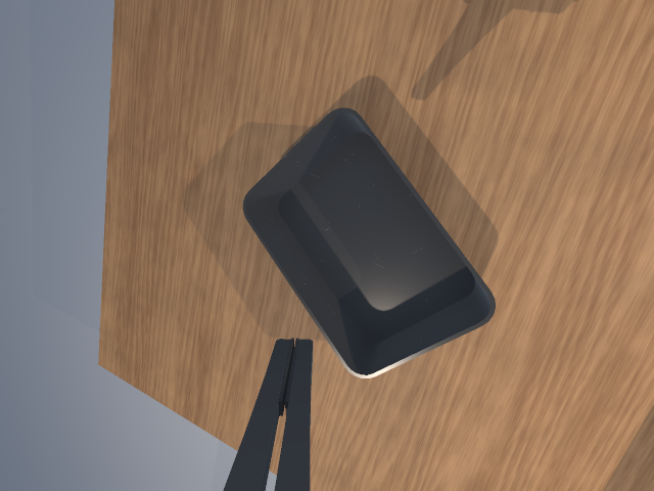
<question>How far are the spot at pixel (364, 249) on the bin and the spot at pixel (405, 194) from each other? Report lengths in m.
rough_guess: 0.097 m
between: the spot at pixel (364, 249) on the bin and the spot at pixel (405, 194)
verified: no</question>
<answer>0.071 m.</answer>
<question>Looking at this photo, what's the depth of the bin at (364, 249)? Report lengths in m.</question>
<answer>0.294 m.</answer>
